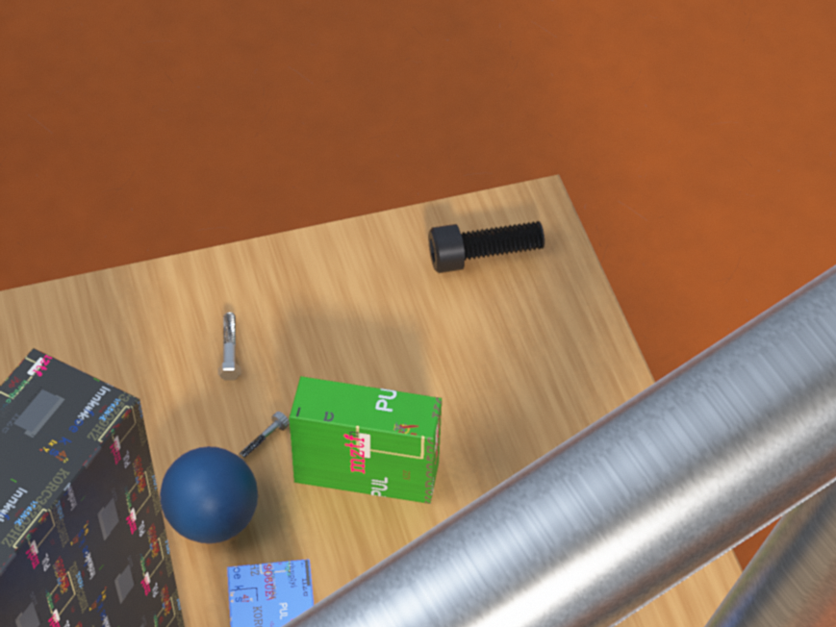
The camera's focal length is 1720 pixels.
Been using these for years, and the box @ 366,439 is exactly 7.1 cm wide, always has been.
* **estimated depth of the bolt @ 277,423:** 85.8 cm
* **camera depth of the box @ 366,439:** 80.5 cm
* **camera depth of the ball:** 79 cm
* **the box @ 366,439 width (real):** 7.1 cm
